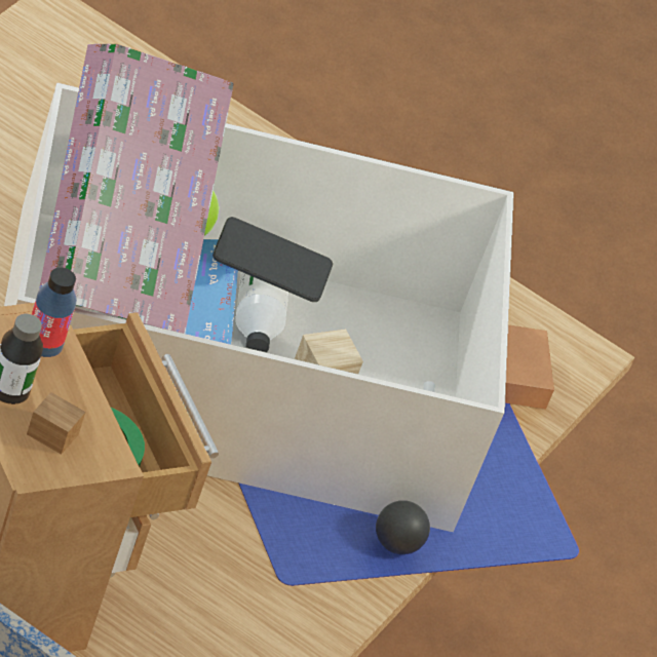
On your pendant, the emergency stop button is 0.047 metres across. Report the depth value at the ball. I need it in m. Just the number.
4.49
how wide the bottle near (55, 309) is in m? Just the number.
0.04
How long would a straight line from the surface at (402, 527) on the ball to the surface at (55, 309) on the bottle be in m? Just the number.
0.59
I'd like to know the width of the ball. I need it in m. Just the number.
0.07
